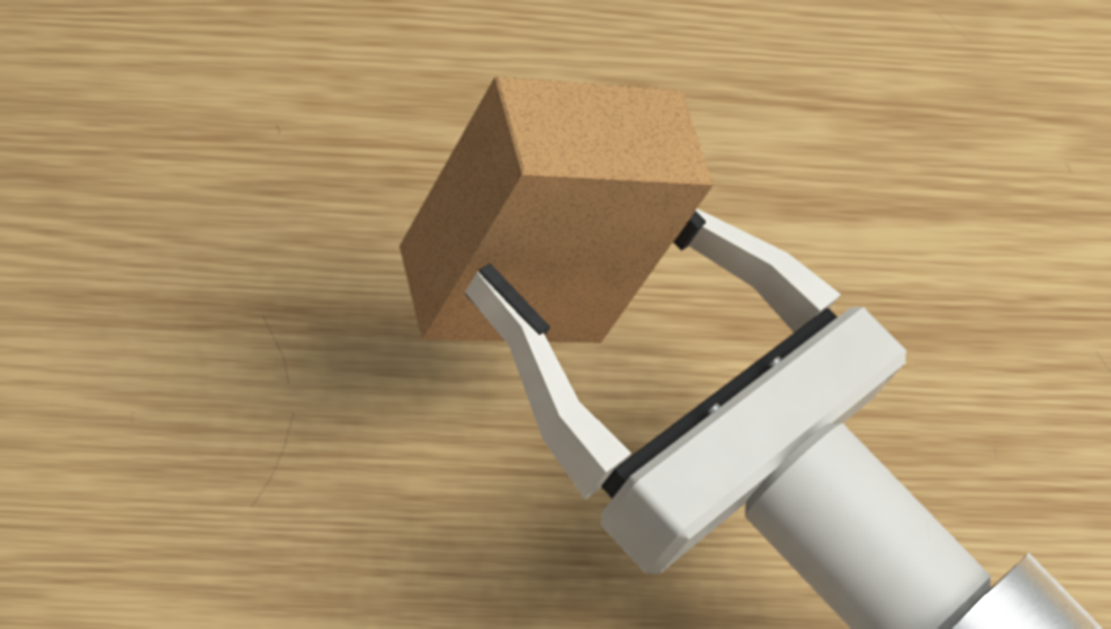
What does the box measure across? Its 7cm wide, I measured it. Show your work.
Physical span = 7.0 cm (as stated)
Answer: 7.0 cm
